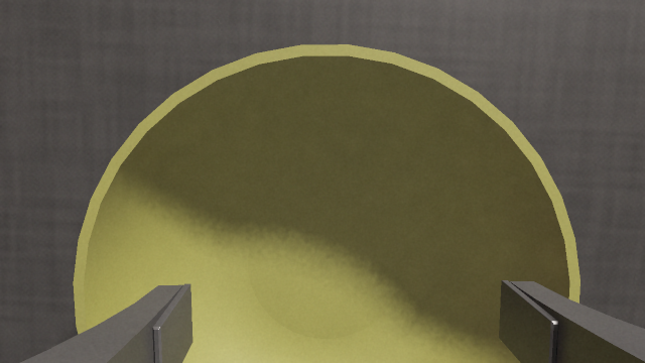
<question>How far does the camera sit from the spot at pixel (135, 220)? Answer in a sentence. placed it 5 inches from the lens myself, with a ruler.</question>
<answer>You said it's 5 inches.</answer>
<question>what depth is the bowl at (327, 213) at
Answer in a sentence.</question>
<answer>The camera is 6 inches from the bowl at (327, 213).</answer>
